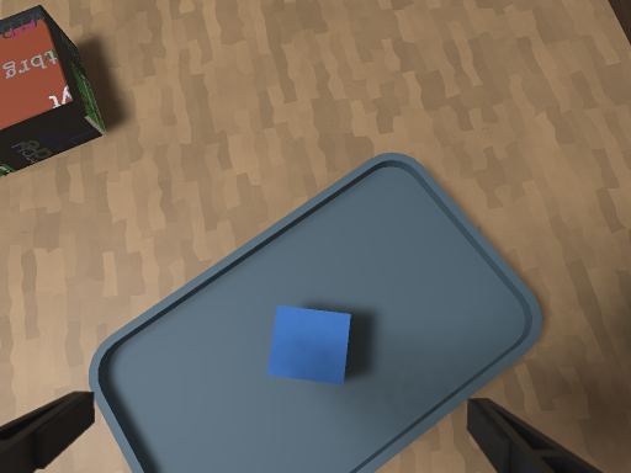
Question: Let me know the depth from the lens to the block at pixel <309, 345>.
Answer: ~0.22 m.

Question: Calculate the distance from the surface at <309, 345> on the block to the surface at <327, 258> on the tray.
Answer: ~0.06 m.

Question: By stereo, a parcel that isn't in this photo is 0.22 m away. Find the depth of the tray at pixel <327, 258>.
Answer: ~0.27 m.

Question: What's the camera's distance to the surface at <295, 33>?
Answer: ~0.31 m.

